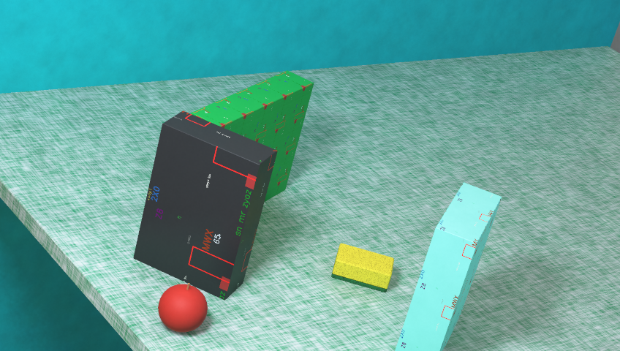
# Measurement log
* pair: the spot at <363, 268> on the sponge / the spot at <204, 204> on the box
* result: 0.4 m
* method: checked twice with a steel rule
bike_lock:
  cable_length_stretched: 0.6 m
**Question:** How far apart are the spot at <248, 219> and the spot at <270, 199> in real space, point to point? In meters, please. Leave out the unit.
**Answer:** 0.5

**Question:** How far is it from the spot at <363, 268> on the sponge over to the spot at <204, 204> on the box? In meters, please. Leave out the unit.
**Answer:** 0.4

